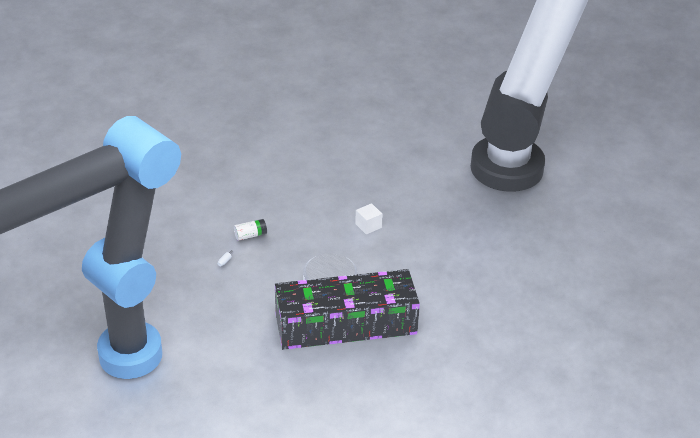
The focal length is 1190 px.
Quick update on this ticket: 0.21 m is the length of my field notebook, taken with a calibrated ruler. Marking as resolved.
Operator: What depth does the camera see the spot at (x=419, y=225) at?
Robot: 2 m
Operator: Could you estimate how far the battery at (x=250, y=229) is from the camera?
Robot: 1.95 m
